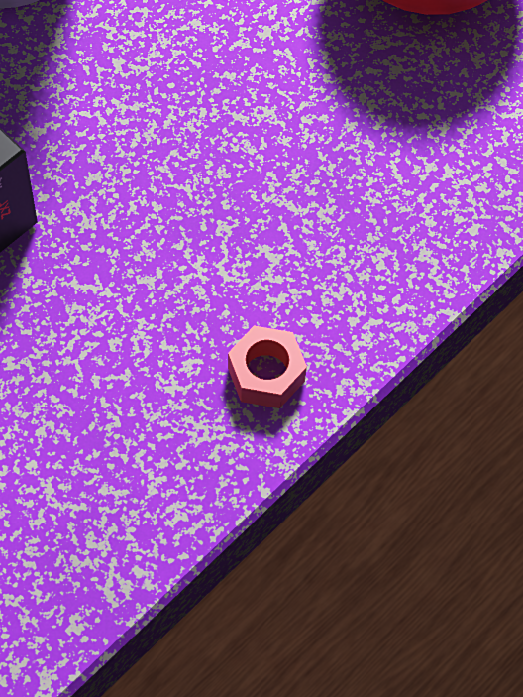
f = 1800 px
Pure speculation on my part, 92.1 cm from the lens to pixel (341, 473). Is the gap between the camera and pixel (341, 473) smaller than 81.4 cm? No
